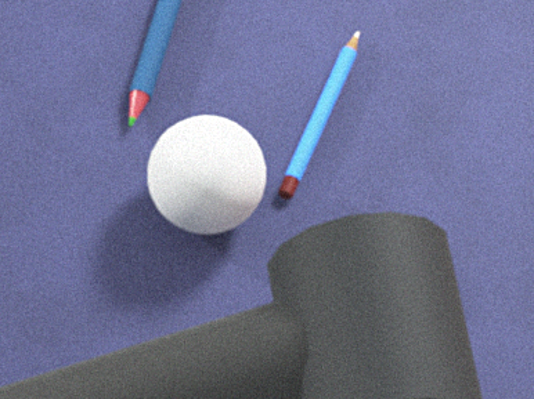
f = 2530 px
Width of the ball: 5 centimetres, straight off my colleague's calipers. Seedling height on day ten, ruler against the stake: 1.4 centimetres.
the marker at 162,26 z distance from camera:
116 centimetres
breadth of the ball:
5 centimetres
